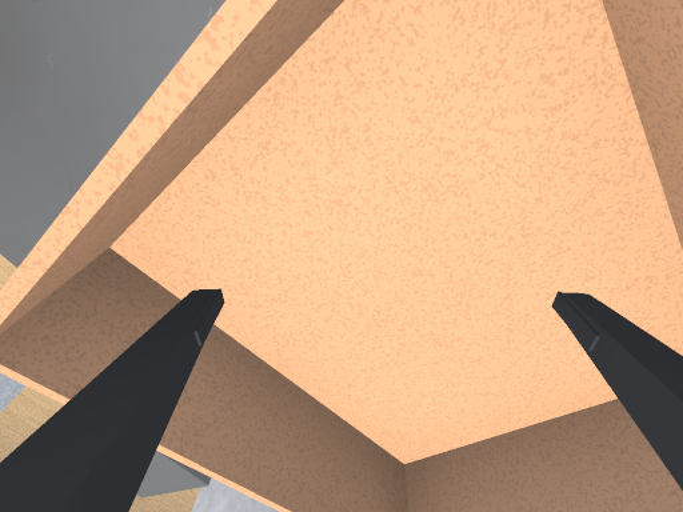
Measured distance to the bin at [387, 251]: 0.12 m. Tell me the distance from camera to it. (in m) 0.12
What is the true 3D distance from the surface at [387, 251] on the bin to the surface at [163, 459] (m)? 1.432
